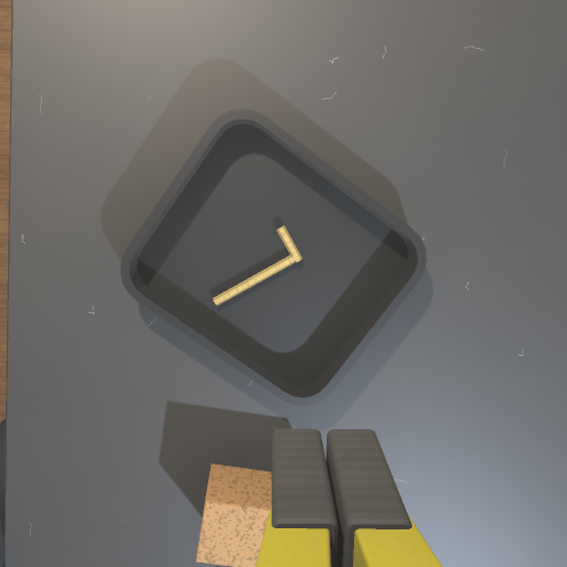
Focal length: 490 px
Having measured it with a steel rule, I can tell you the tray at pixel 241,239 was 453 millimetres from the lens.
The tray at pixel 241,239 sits 453 millimetres from the camera.
